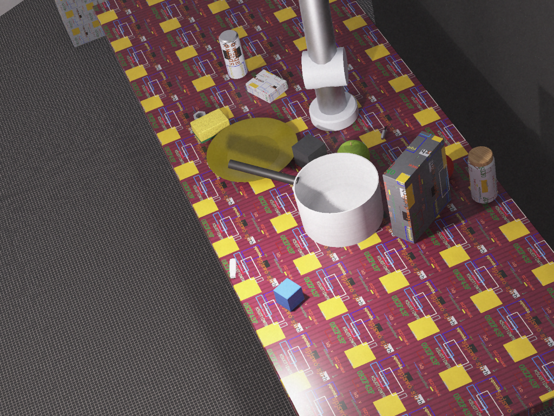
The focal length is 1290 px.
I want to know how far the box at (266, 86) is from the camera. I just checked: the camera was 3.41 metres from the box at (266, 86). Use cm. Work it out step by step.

Distance from the camera: about 341.0 cm, as given
So the depth is 341.0 cm.
